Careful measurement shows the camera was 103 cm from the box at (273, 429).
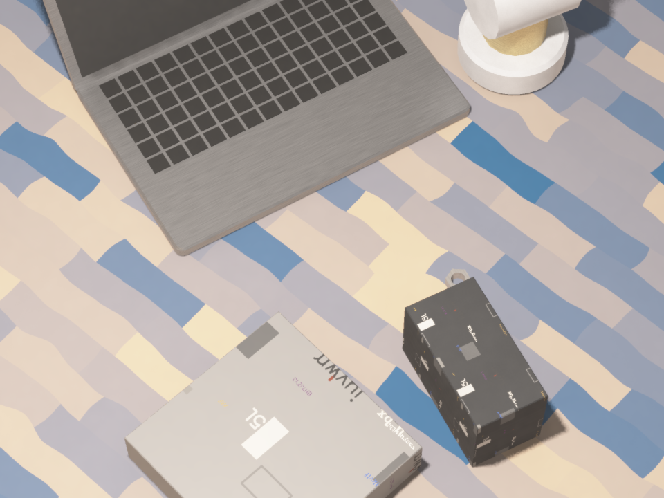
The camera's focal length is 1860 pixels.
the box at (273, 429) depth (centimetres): 103
